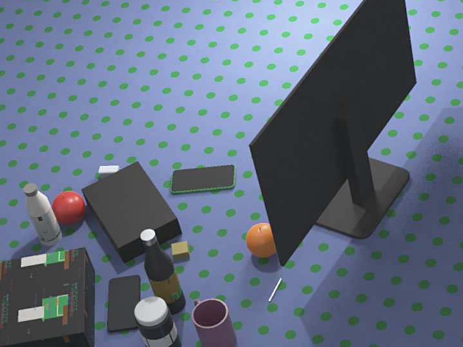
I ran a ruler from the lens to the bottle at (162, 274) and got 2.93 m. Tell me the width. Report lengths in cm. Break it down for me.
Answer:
Depth = 293.0 cm, as given
Endpoints: (148, 276), (174, 267)
Size in pixels = √((174 − 148)² + (276 − 267)²) = 28 px
Focal length ≈ 1430 px
Physical size = depth × size in pixels / focal length = 293.0 × 28 / 1430 = 5.7 cm
